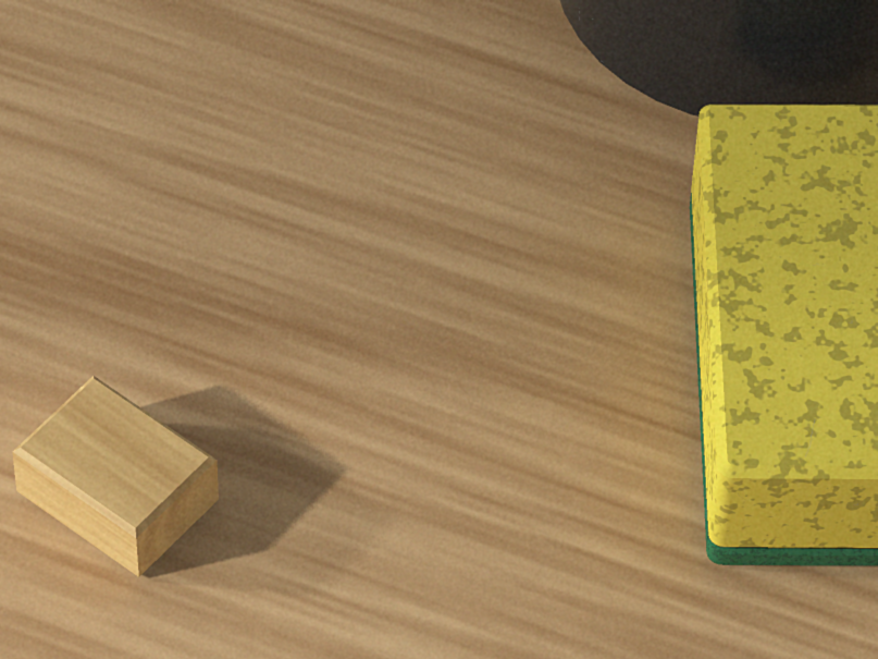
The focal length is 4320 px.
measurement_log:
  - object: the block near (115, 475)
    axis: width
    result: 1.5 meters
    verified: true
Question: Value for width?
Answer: That 1.5 meters doesn't fit this picture. I'd estimate 0.039 meters.

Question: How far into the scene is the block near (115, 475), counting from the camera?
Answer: 0.926 meters

